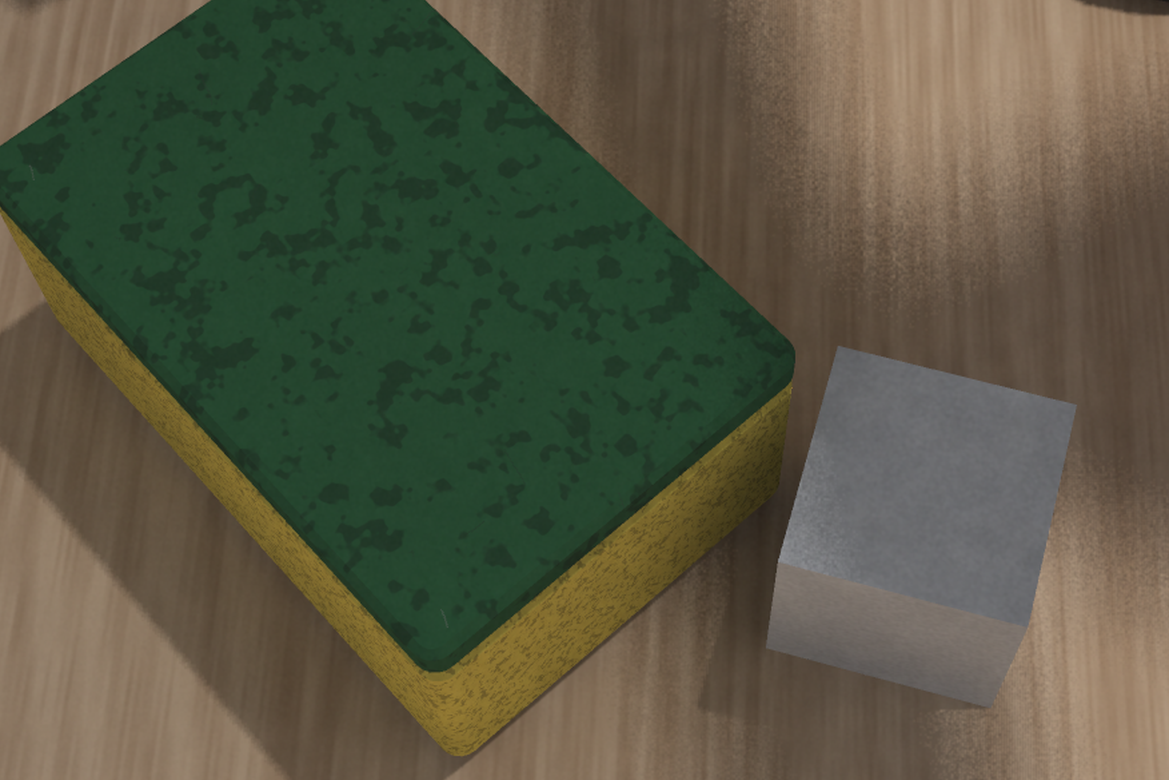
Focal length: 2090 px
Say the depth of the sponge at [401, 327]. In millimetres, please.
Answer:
247 mm
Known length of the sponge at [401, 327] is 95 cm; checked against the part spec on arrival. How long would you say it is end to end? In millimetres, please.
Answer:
Roughly 95 mm. The 95 cm figure must have the wrong number or unit.
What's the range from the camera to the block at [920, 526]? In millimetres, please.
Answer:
245 mm
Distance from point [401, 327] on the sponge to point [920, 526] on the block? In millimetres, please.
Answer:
65 mm
